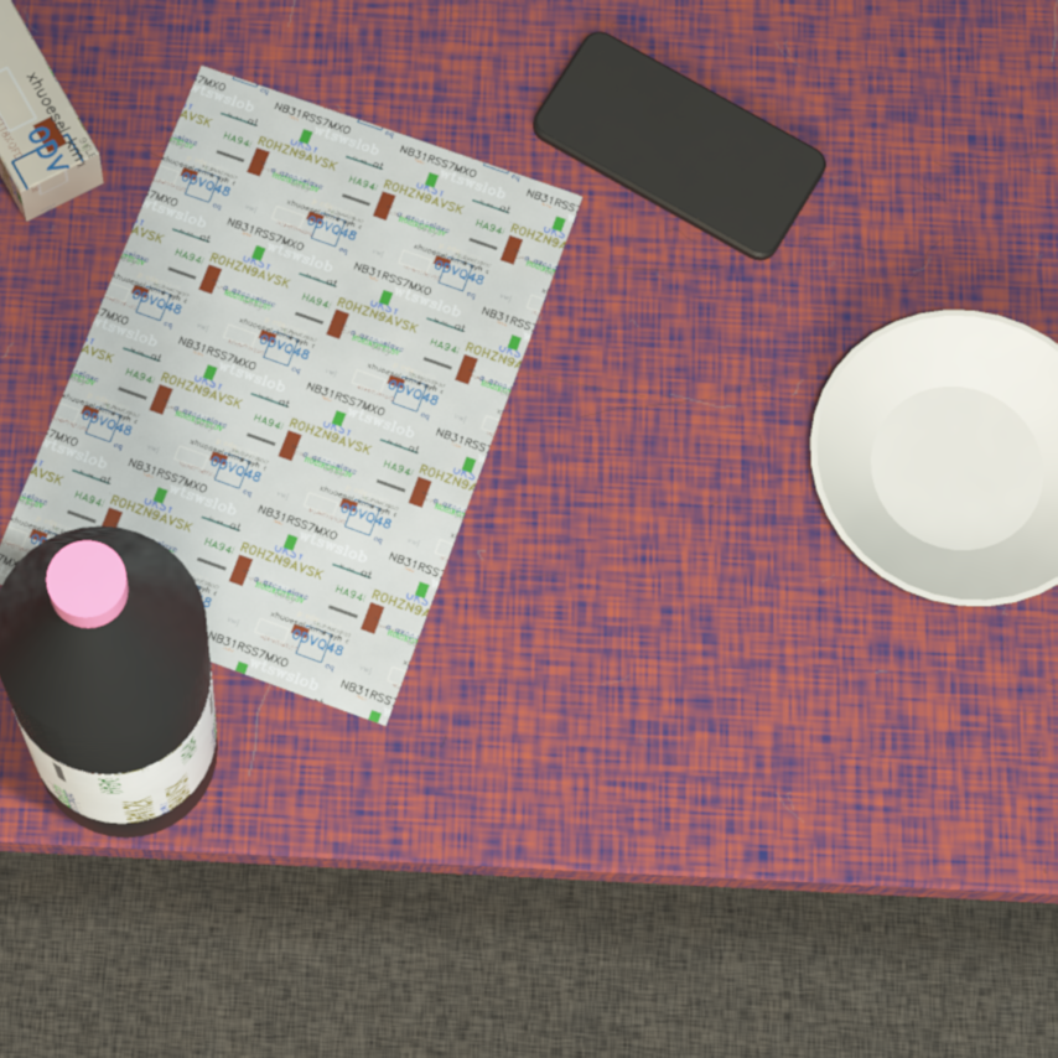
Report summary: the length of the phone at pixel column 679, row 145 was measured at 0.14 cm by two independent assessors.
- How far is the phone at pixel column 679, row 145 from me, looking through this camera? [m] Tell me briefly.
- About 1.42 m.
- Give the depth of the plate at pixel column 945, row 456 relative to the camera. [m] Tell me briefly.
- Approximately 1.37 m.
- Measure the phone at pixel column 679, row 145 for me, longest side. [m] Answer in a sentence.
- That 0.14 cm doesn't fit this picture. I'd estimate 0.14 m.
